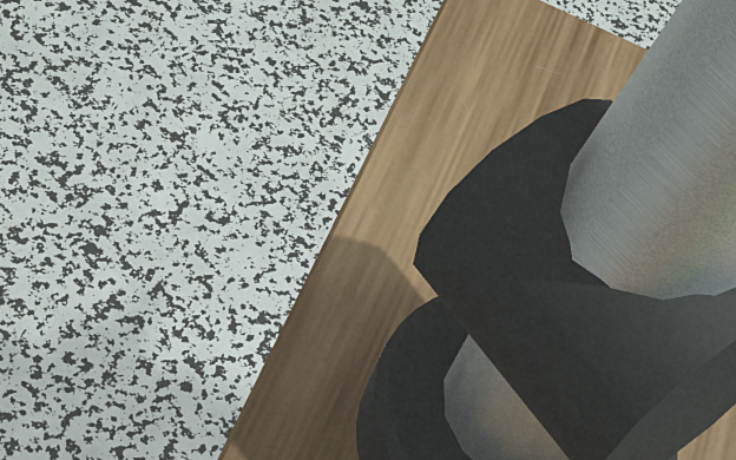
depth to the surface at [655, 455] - 24.4in
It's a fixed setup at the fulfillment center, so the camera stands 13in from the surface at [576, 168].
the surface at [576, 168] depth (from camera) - 13in
